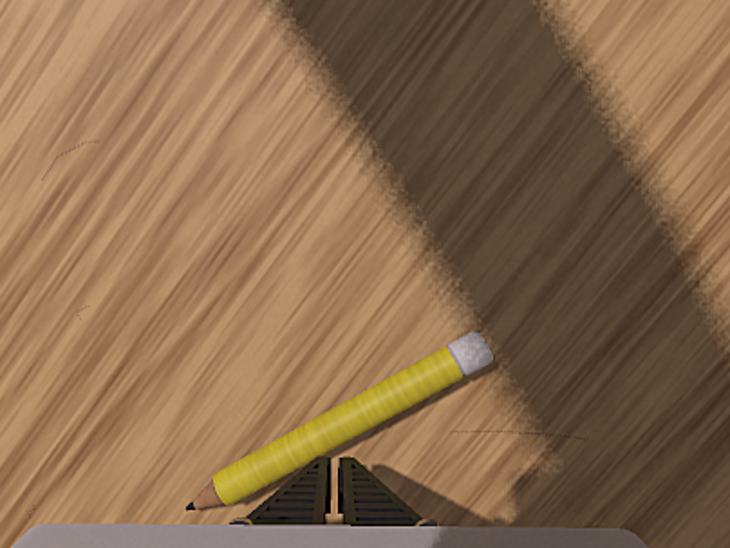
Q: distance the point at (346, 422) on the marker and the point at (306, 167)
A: 0.079 m.
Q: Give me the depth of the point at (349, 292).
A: 0.173 m.
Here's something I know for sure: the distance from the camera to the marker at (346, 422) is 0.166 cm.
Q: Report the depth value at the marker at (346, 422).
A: That 0.166 cm doesn't fit this picture. I'd estimate 0.166 m.
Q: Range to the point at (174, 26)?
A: 0.161 m.
